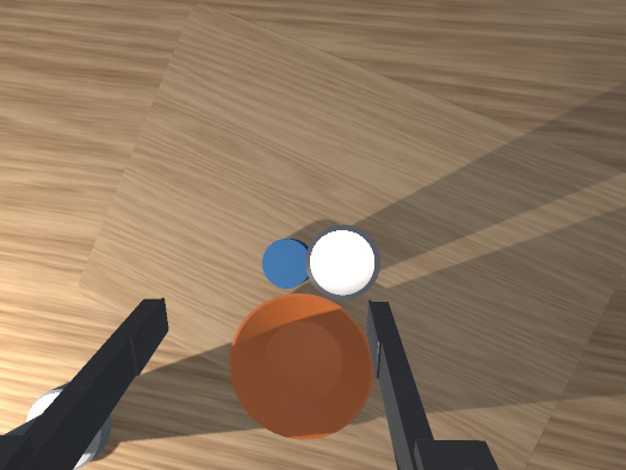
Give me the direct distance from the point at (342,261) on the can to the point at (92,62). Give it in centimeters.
38
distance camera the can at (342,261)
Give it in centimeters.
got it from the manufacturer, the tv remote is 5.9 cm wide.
27
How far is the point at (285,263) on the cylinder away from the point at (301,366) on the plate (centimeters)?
11
